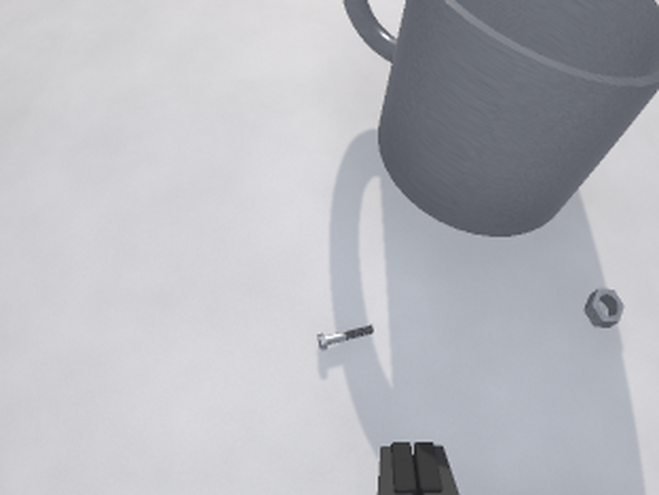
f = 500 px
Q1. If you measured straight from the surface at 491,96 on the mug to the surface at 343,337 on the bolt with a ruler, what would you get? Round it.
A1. 3 inches

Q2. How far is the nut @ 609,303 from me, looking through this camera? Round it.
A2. 6 inches

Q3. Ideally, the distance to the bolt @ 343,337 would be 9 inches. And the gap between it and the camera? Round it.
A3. 6 inches

